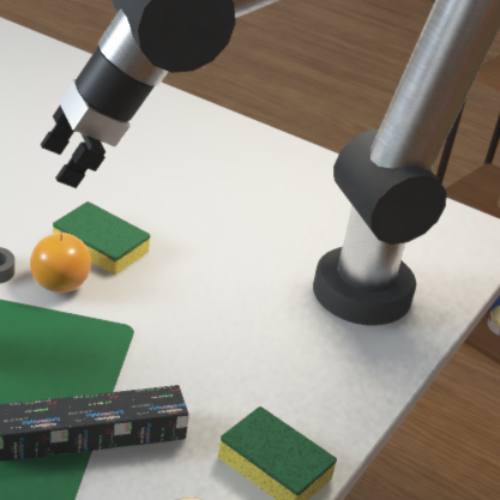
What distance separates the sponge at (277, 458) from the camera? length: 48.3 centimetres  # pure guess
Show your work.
Real size ≈ 10.6 cm
Opposite edges: (234, 426), (319, 488)
Size in pixels = √((319 - 234)² + (488 - 426)²) = 105 px
Focal length ≈ 1080 px
Depth = focal length × real size / size in pixels = 1080 × 10.6 / 105 = 109.0 cm
